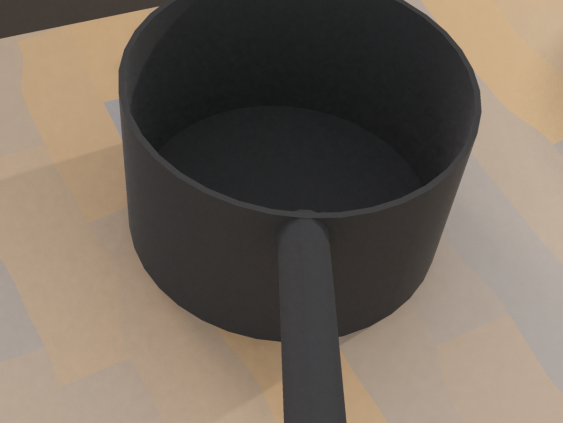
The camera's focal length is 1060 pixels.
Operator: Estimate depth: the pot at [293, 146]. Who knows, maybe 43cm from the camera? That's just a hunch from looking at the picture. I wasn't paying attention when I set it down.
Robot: 59cm.
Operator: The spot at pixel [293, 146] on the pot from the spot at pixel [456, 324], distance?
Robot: 14cm.
